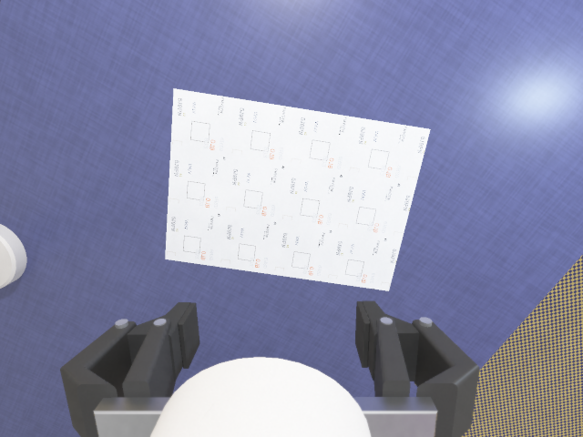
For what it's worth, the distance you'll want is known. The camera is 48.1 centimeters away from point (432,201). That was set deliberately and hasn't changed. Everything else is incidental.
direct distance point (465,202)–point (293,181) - 25.2 centimeters
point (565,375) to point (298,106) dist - 177.7 centimeters
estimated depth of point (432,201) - 48.1 centimeters
